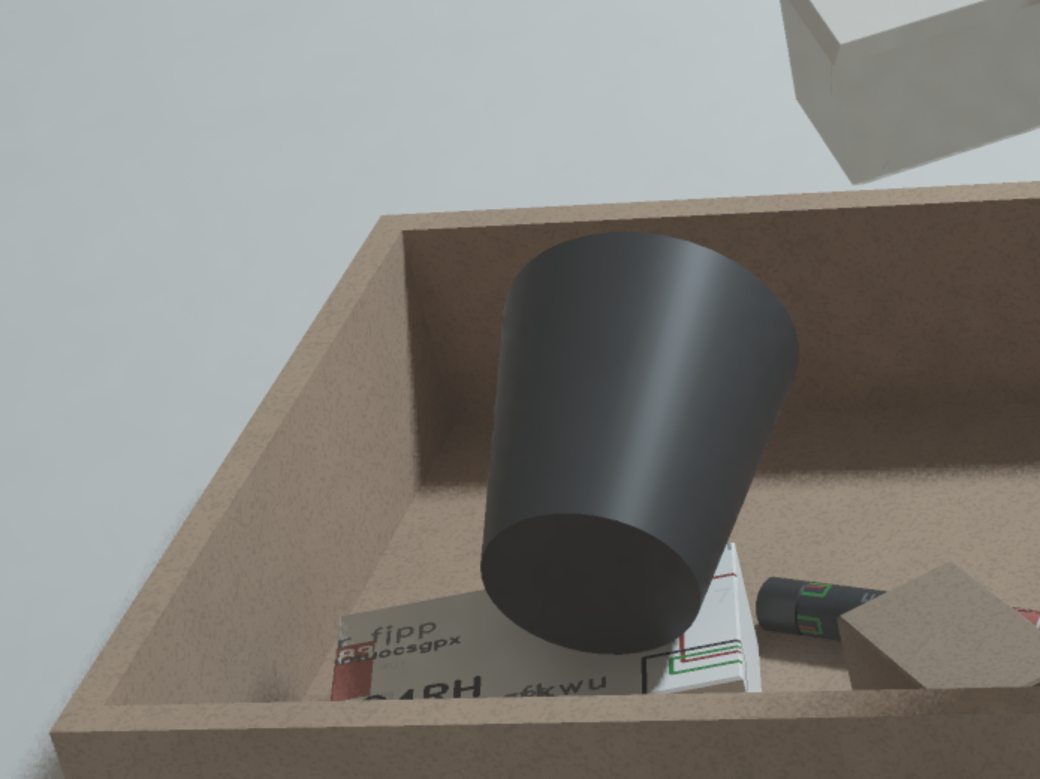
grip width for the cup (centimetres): 7
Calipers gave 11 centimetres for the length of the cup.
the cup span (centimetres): 11
